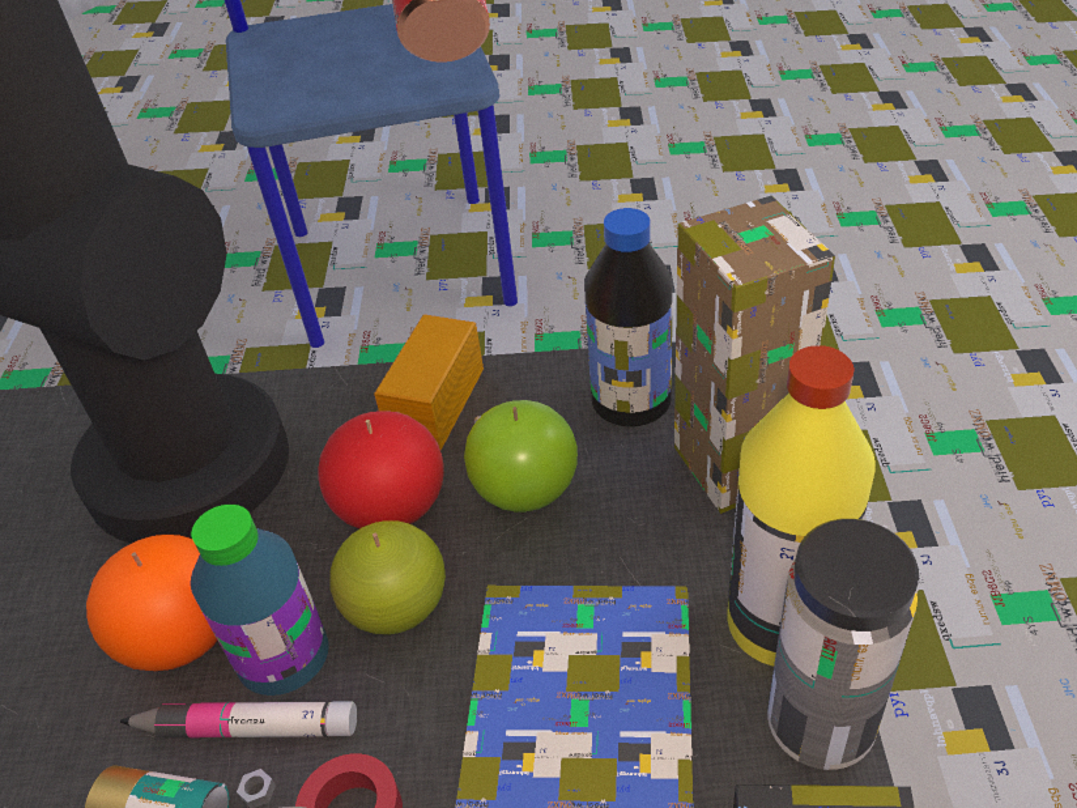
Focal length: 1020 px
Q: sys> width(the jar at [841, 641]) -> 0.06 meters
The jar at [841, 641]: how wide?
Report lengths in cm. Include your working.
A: True size ≈ 6.0 cm (from the question)
So the width is 6.0 cm.
